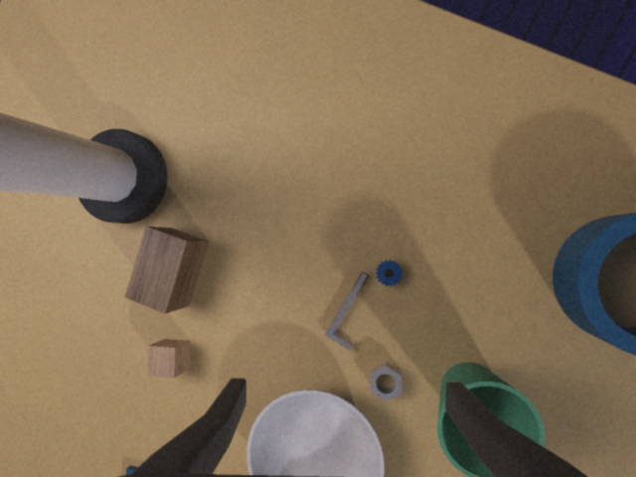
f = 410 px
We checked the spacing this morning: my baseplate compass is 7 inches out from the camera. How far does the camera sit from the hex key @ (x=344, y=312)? Depth: 13.9 inches.
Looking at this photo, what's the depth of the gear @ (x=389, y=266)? I'd say 13.5 inches.
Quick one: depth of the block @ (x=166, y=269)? Roughly 13.7 inches.
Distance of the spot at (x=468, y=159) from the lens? I'd estimate 13.4 inches.
